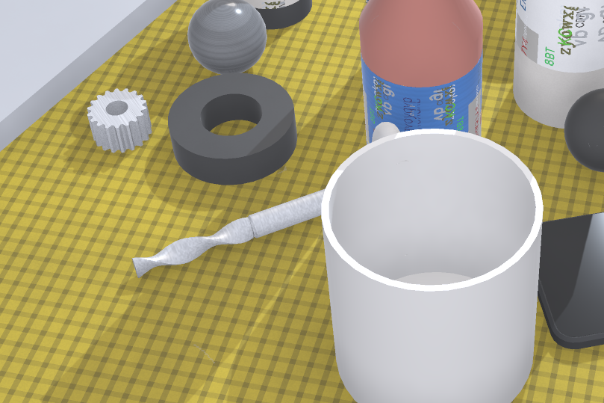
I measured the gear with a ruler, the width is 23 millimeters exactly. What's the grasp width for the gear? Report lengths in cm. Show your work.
True span = 2.3 cm, as given
So the width is 2.3 cm.
